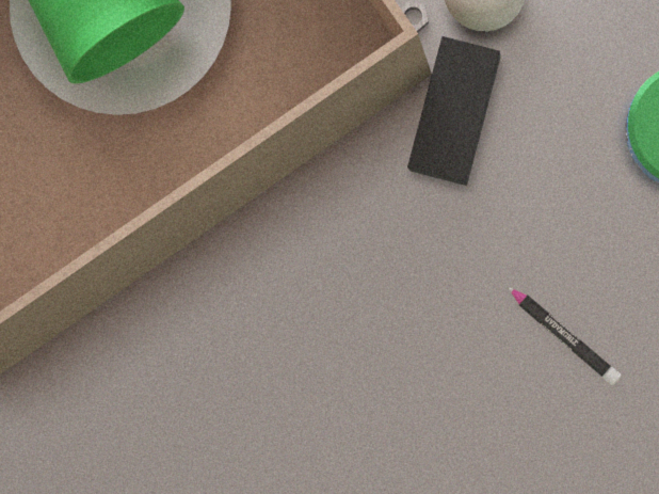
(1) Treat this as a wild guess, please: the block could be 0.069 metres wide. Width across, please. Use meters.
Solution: 0.041
